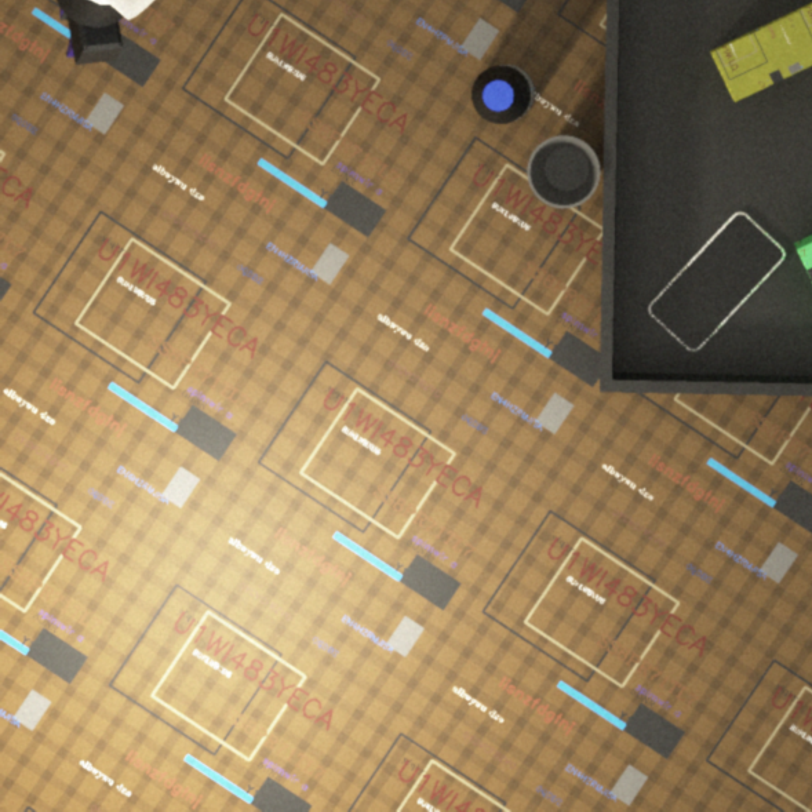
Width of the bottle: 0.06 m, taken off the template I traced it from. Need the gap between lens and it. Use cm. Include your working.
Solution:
True span ≈ 6.0 cm, as given
Edge pixels: (472, 94), (534, 94)
Apparent span = 534 − 472 = 62 px
Focal length ≈ 3070 px
Distance = focal length × true span / apparent span = 3070 × 6.0 / 62 = 297.1 cm
